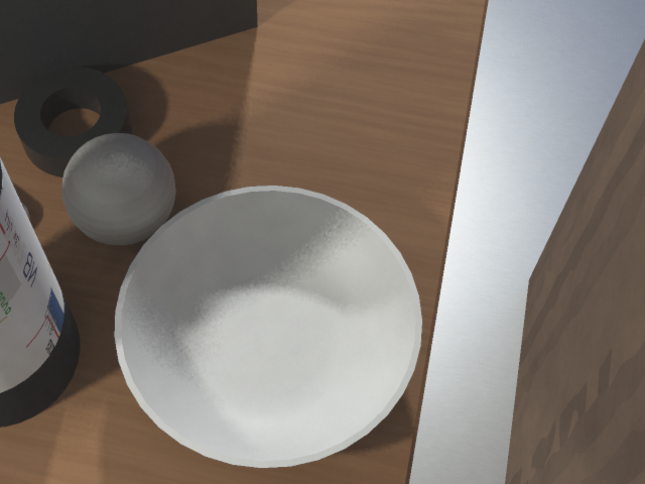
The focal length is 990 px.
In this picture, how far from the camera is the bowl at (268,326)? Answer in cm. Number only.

48.4

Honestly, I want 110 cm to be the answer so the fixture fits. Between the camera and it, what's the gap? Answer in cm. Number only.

48.4

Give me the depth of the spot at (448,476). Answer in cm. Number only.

123.9

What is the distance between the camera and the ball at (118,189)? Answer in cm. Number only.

46.3

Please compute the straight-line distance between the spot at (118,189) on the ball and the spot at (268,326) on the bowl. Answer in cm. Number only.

9.8

